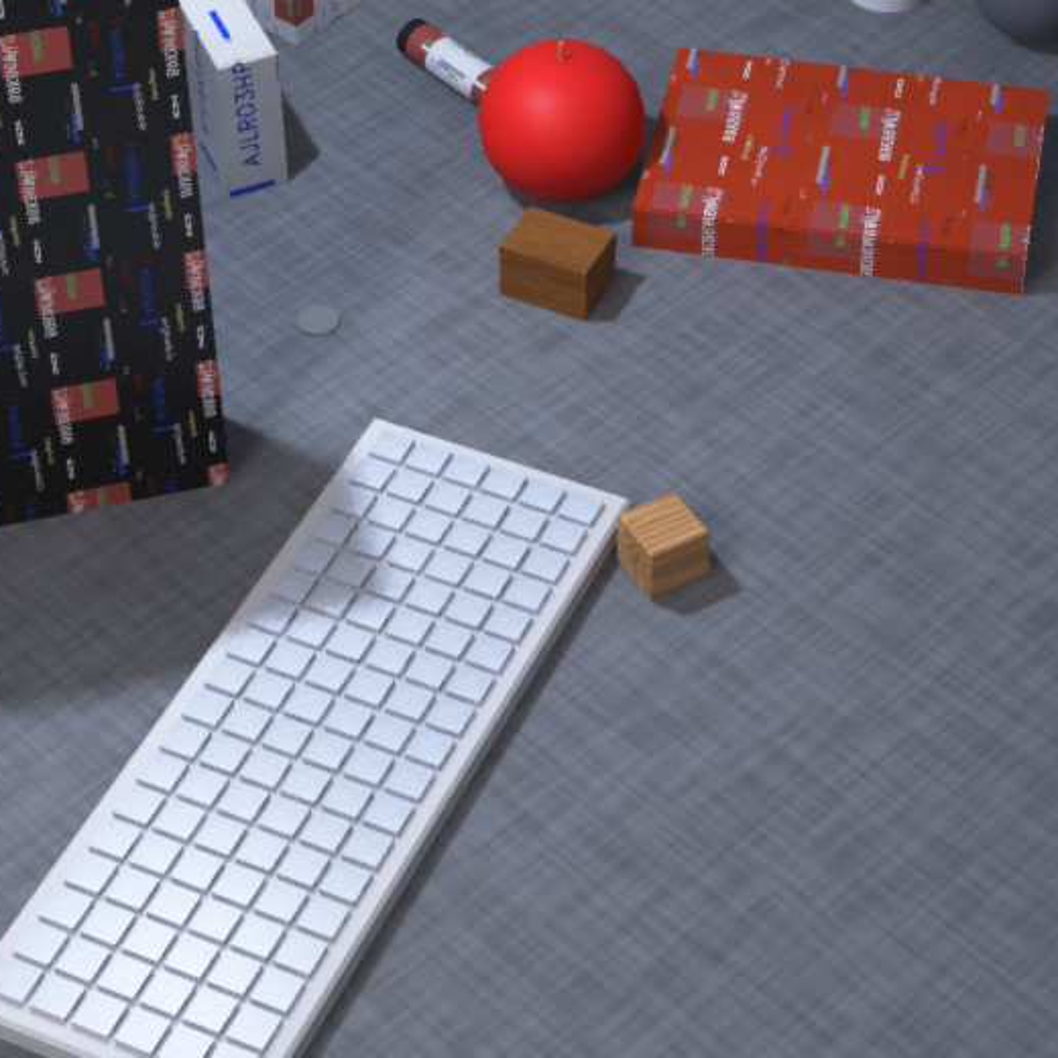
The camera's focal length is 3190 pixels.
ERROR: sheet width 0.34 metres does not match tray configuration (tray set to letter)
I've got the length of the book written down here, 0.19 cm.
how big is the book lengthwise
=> Roughly 0.19 metres. The 0.19 cm figure must have the wrong number or unit.
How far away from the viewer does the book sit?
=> 1.59 metres
